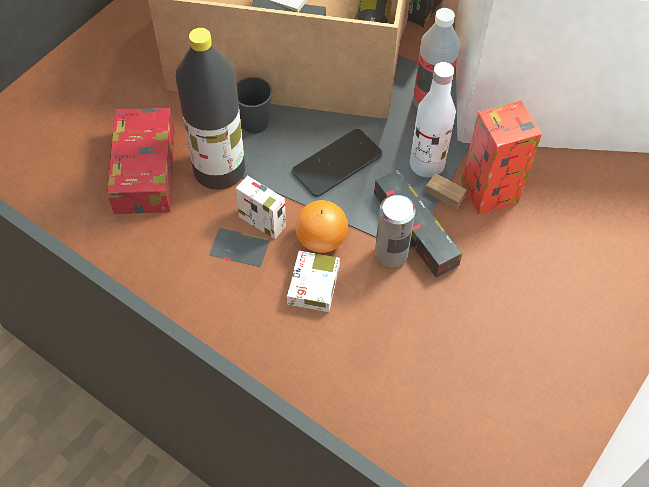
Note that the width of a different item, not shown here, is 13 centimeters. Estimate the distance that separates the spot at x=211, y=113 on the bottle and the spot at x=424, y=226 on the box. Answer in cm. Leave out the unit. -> 38
